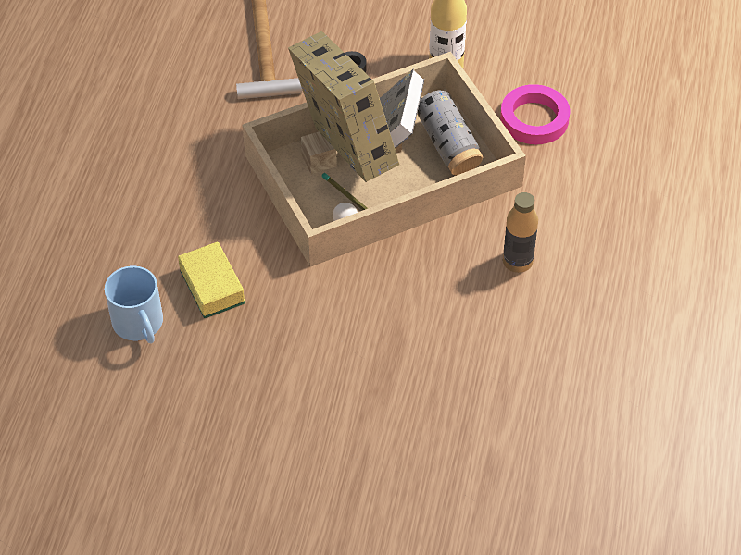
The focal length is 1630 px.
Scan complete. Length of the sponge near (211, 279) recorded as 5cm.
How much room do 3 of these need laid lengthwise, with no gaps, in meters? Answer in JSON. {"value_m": 0.15}
